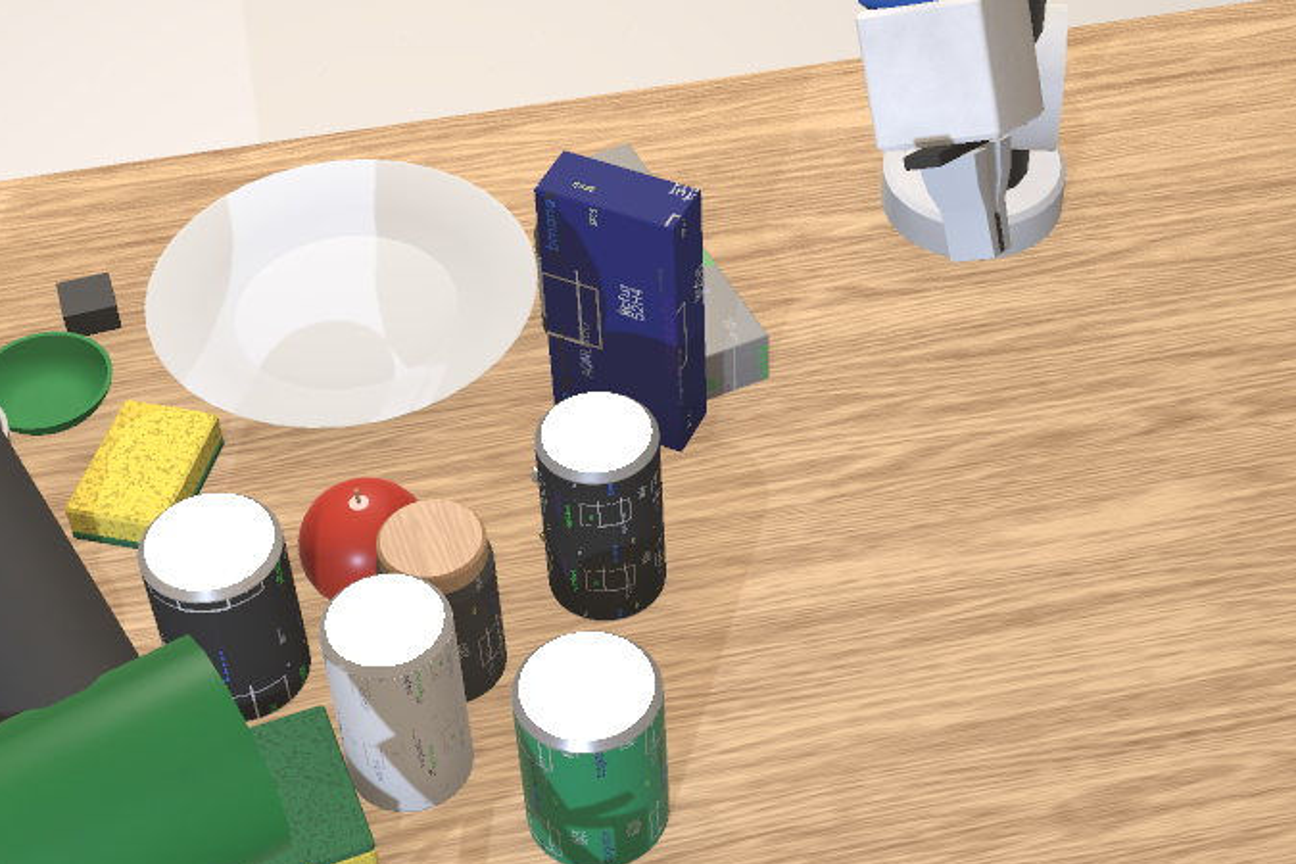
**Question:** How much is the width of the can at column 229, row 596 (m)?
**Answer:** 0.07 m wide.

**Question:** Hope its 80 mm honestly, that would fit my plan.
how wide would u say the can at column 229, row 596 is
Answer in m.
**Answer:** My estimate is 0.07 m.

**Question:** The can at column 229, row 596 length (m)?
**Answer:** It's about 0.125 m long.

